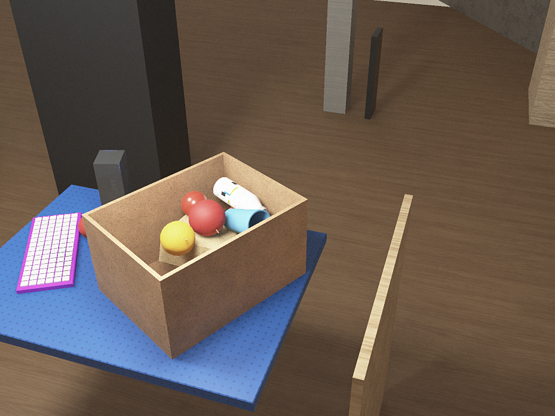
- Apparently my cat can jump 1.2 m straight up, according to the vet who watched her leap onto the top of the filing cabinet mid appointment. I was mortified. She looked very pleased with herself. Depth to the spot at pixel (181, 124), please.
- Approximately 2.74 m.
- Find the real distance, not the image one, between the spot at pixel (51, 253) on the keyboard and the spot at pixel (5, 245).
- Roughly 0.15 m.
